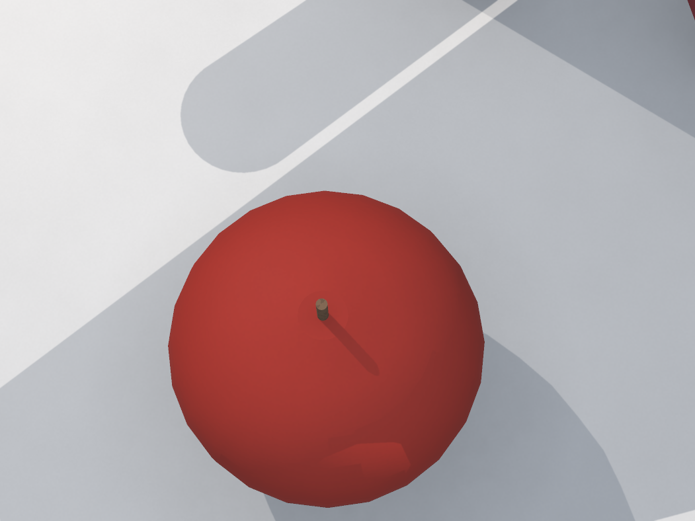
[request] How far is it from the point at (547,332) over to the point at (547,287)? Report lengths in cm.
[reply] approx. 1.3 centimetres
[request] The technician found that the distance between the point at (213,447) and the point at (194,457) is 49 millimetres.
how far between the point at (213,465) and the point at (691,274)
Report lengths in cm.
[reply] approx. 14.5 centimetres
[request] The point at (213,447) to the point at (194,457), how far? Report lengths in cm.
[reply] 4.9 centimetres
